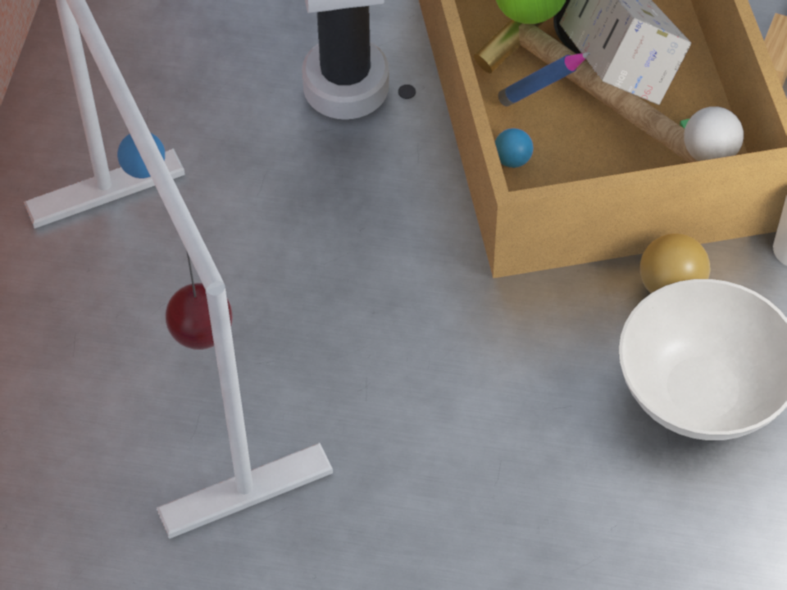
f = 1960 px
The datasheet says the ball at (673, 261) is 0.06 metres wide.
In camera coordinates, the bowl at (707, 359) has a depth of 1.78 metres.
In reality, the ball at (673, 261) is 0.06 metres wide.
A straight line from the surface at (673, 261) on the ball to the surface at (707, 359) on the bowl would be 0.09 metres long.
